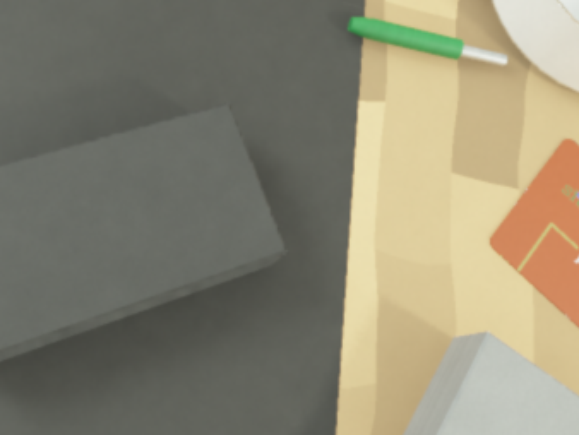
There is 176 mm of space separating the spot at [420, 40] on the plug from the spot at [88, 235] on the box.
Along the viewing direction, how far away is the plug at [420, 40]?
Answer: 317 mm
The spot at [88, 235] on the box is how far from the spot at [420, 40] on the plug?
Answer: 176 mm
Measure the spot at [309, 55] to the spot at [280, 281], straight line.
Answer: 104 mm
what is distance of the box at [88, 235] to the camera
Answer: 237 mm
